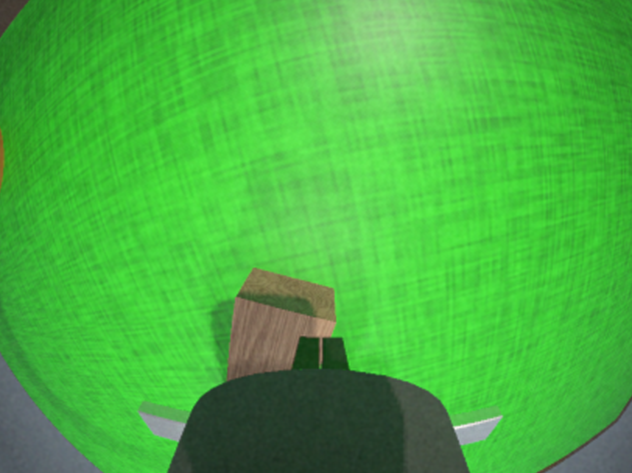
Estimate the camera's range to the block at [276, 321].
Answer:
0.133 metres
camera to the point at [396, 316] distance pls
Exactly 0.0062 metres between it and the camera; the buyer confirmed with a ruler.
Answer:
That 0.0062 metres doesn't fit this picture. I'd estimate 0.174 metres.
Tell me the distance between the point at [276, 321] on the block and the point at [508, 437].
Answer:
0.377 metres
